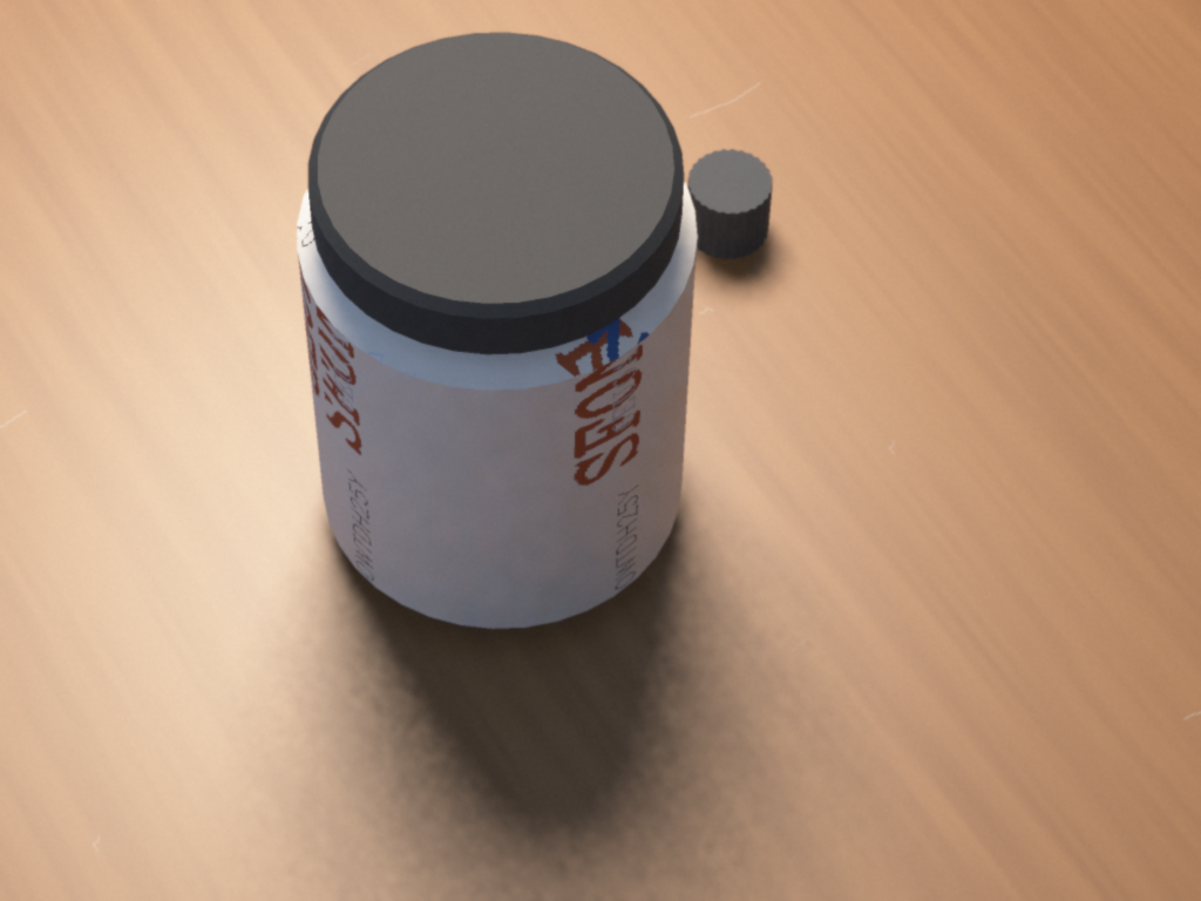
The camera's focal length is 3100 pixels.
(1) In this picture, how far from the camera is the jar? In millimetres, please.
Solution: roughly 577mm
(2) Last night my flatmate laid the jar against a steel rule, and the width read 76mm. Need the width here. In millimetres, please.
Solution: 76mm
